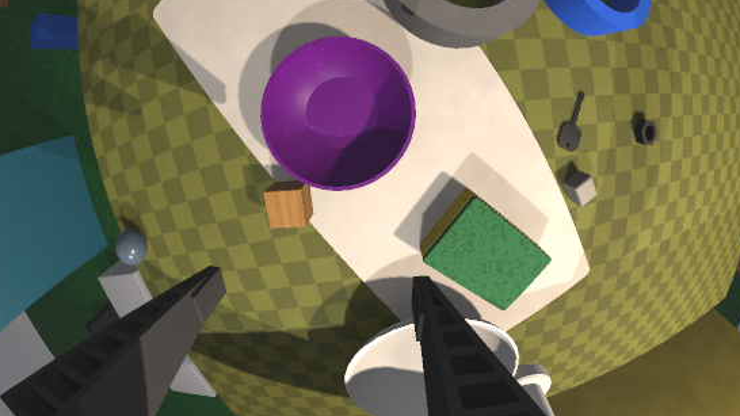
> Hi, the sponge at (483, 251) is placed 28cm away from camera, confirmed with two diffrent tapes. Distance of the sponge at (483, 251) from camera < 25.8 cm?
no
